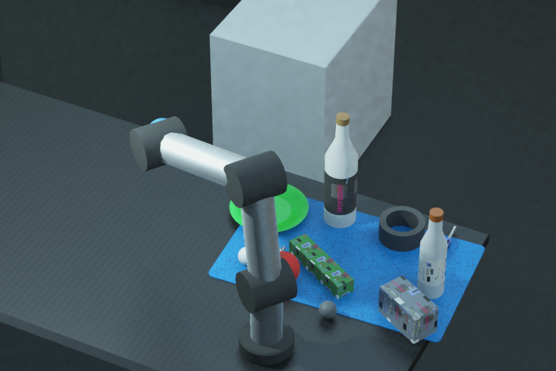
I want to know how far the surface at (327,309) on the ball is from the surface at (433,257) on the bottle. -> 0.26 meters
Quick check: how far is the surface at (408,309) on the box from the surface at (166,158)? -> 0.62 meters
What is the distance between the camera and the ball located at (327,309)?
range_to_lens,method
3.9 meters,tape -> 3.9 meters
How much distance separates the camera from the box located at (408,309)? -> 3.84 meters
